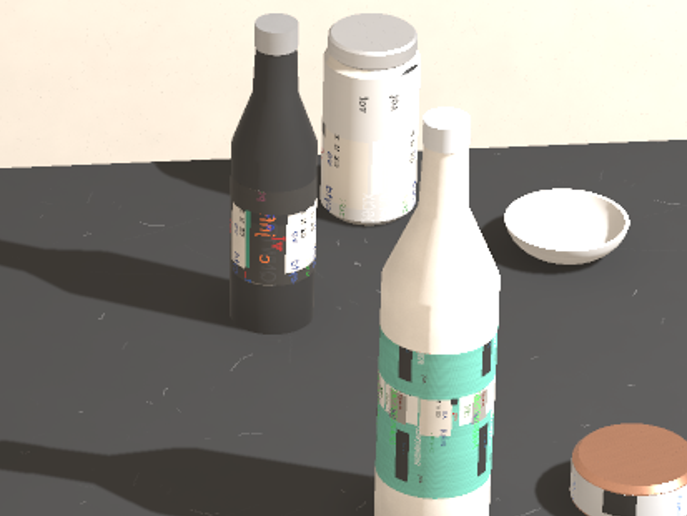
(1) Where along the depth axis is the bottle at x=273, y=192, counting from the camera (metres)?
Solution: about 3.27 m
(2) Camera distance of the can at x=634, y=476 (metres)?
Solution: about 3.11 m
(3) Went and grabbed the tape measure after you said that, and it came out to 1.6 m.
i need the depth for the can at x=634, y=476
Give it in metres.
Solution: 1.6 m
